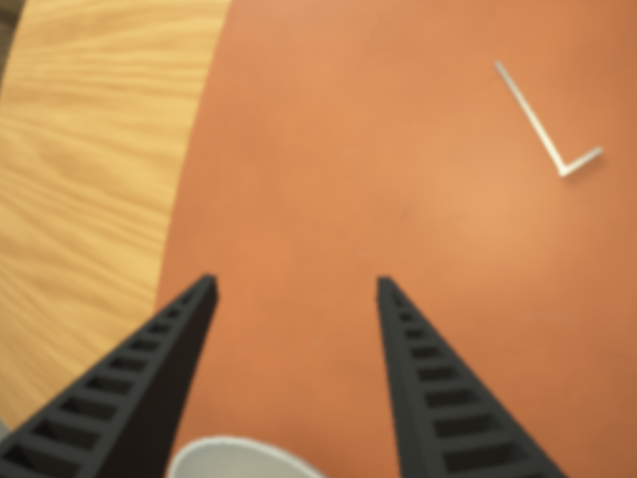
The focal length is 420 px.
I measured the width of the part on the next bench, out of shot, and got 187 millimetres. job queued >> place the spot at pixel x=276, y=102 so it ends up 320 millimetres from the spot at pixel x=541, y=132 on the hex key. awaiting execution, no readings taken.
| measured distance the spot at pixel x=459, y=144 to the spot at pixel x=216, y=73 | 139 millimetres |
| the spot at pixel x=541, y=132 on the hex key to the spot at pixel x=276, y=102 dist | 128 millimetres |
